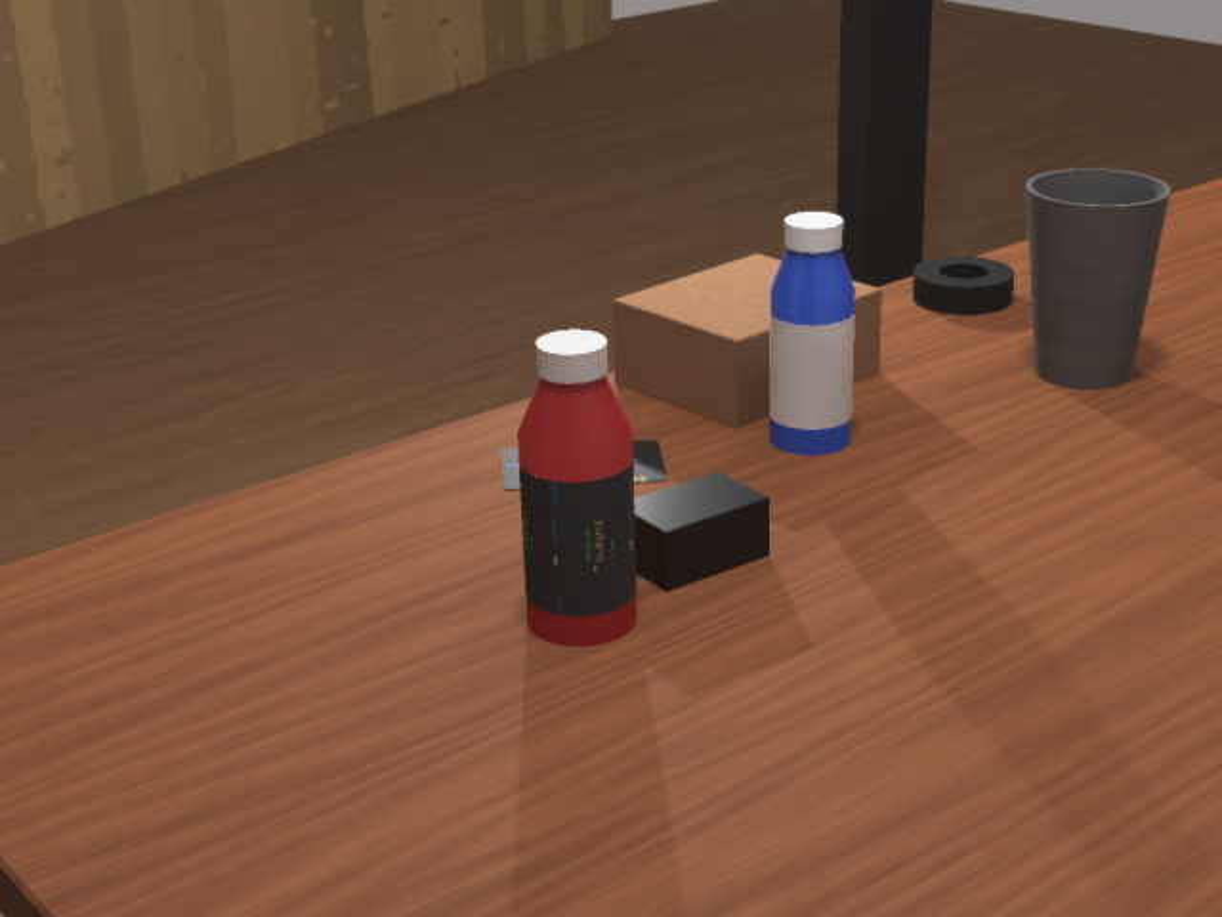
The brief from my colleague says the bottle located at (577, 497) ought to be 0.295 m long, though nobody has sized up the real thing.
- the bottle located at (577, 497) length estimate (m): 0.138
